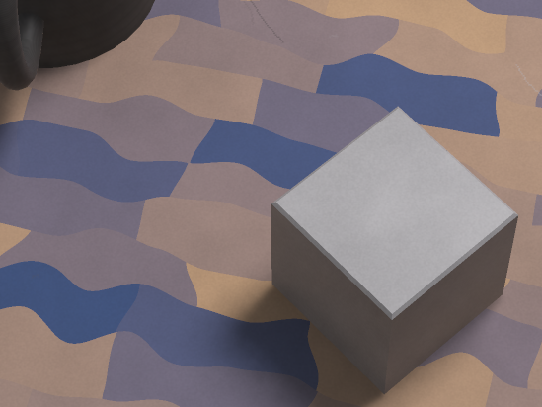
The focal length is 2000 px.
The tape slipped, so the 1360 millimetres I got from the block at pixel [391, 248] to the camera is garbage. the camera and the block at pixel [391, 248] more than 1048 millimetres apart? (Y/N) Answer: N
